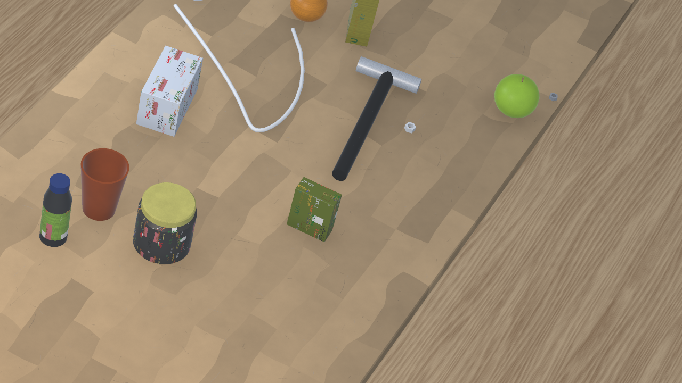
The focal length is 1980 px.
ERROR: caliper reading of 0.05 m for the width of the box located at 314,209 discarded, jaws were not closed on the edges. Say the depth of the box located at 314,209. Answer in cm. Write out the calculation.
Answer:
Actual size ≈ 7.2 cm
Edge pixels: (292, 199), (334, 219)
Size in pixels = √((334 − 292)² + (219 − 199)²) = 47 px
Distance from the camera = focal length × actual size / size in pixels = 1980 × 7.2 / 47 = 303.3 cm
